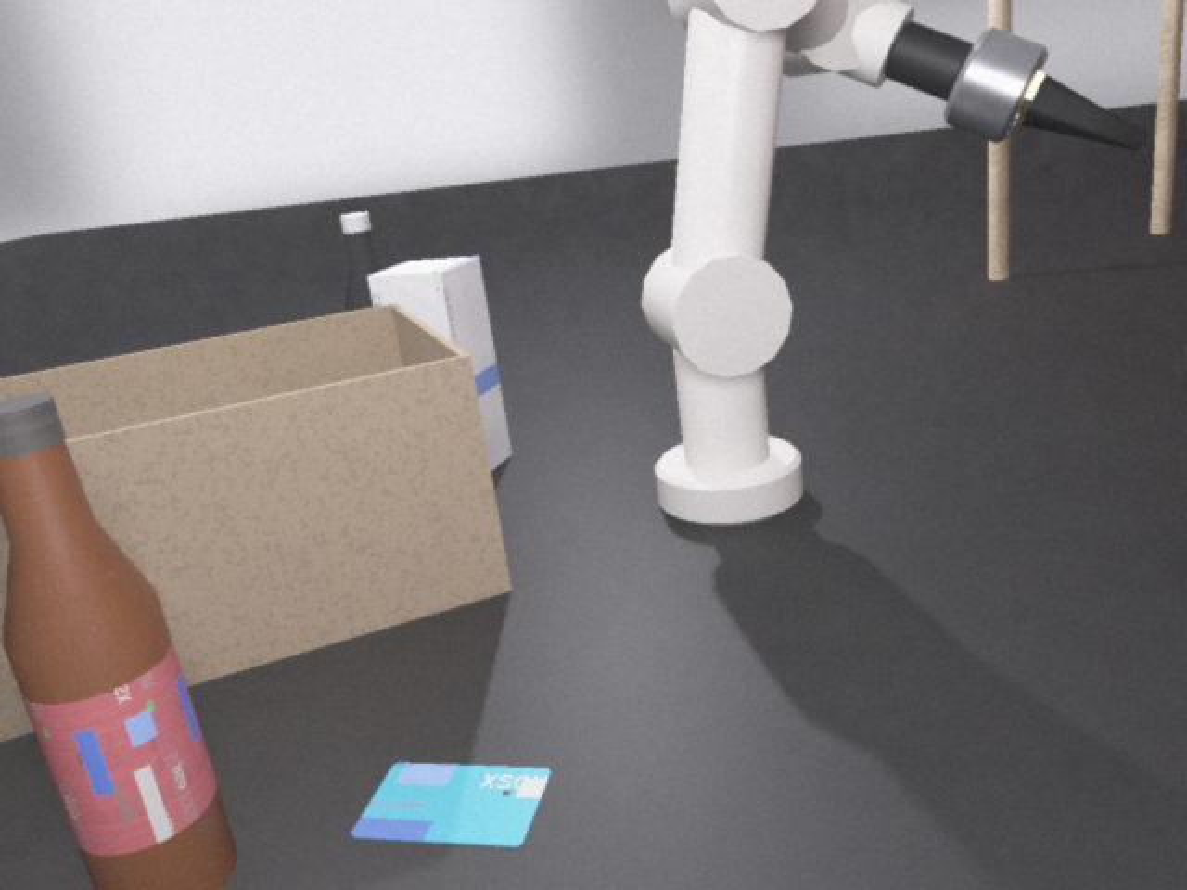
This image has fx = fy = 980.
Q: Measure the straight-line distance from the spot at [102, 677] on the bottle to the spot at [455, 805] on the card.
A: About 0.175 m, straight-line.
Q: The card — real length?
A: My estimate is 0.085 m.
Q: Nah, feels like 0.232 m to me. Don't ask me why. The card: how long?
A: 0.085 m or so.
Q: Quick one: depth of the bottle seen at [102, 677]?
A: I'd estimate 0.392 m.
